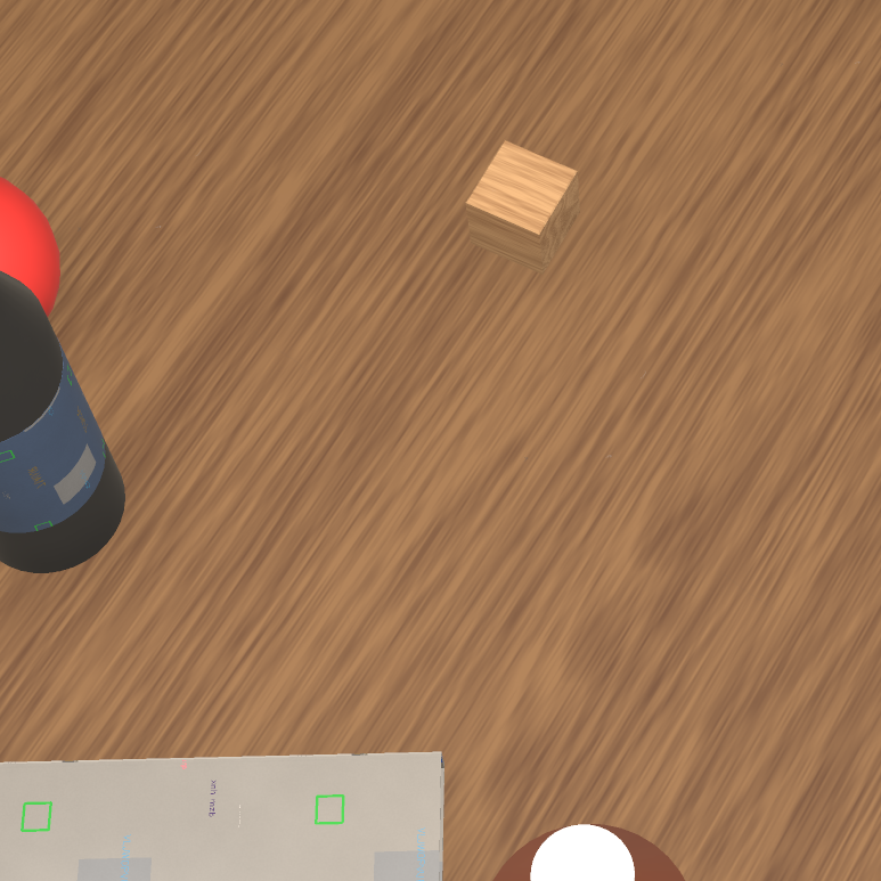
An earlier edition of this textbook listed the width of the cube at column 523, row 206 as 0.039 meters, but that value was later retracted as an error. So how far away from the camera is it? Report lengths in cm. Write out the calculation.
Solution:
True size ≈ 4.5 cm
Opposite edges: (475, 185), (570, 227)
Apparent size = √((570 - 475)² + (227 - 185)²) = 104 px
Focal length ≈ 2450 px
Distance = focal length · true size / apparent size = 2450 · 4.5 / 104 = 106.0 cm
